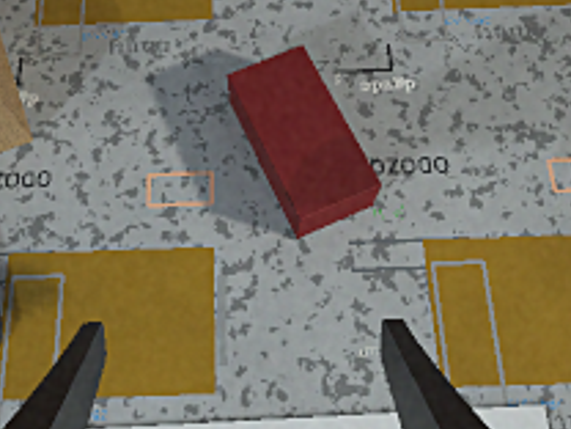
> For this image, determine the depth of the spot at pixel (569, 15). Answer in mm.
about 315 millimetres
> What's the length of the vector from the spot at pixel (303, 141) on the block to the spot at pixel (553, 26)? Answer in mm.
about 148 millimetres
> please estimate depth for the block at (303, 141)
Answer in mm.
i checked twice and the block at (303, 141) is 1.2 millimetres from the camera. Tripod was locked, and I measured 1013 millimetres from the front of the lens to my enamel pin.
That 1.2 millimetres doesn't fit this picture. I'd estimate 258 millimetres.
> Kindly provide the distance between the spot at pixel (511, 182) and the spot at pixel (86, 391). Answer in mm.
about 207 millimetres
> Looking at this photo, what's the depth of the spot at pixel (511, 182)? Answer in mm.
about 283 millimetres
